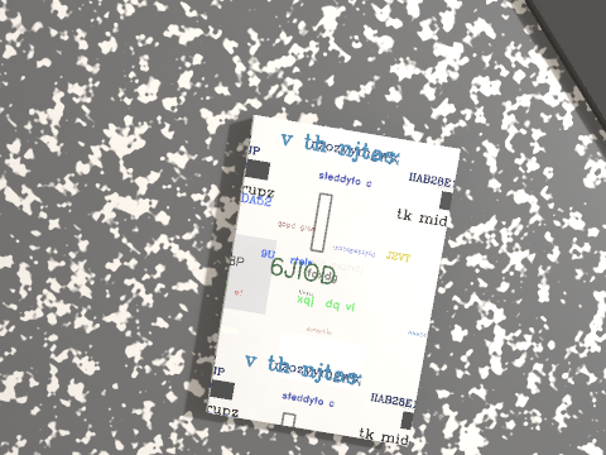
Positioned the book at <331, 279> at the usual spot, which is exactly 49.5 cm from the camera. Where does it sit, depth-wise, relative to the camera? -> 49.5 cm
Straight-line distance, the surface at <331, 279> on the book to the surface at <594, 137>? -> roughly 22.5 cm
